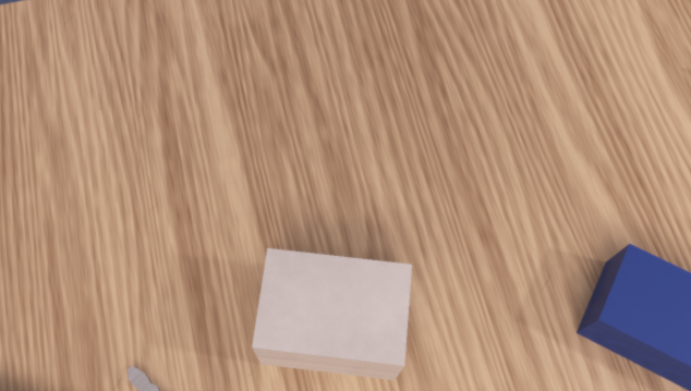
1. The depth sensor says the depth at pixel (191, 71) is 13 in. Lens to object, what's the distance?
13 in
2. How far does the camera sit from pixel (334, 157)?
12.4 in
